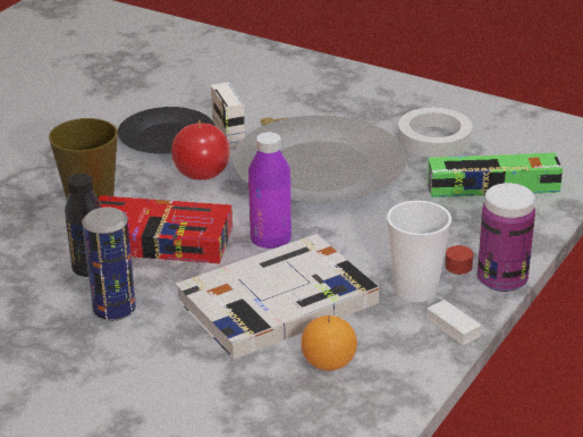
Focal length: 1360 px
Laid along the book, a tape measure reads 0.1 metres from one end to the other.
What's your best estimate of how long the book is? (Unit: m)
The longest visible dimension of the book is 0.1 metres.

